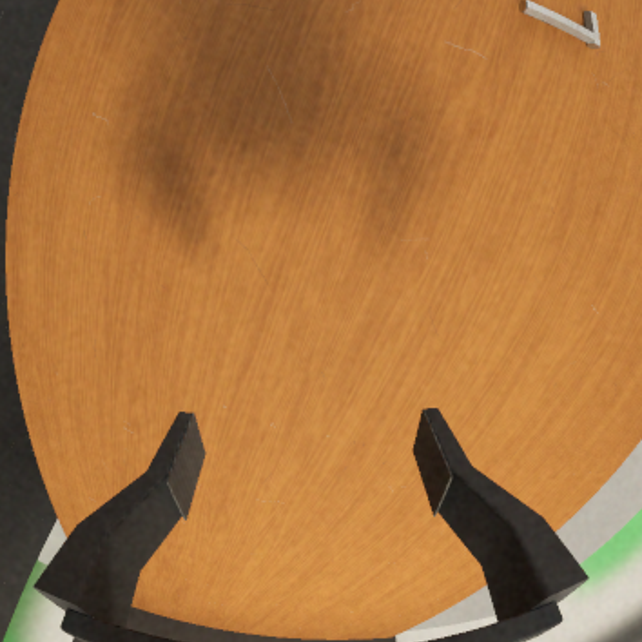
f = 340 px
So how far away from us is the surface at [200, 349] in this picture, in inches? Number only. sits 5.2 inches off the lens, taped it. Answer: 5.2
